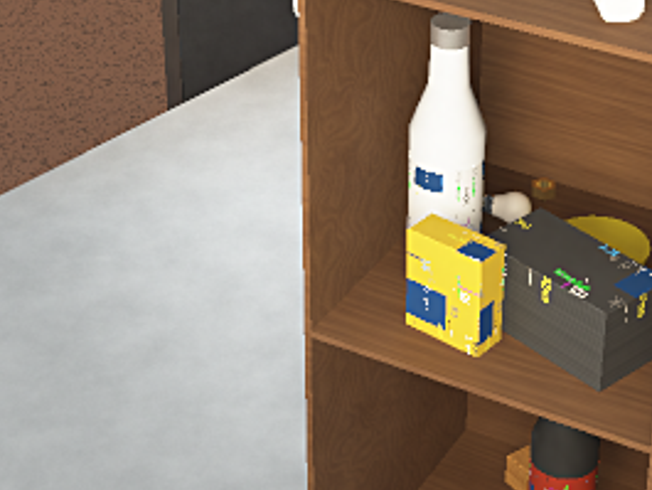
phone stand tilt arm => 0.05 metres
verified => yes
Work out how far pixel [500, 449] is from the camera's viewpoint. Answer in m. 1.81 metres
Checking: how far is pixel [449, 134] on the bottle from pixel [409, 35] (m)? 0.1 metres
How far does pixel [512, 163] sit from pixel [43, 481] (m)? 0.55 metres
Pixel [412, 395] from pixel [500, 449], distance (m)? 0.17 metres
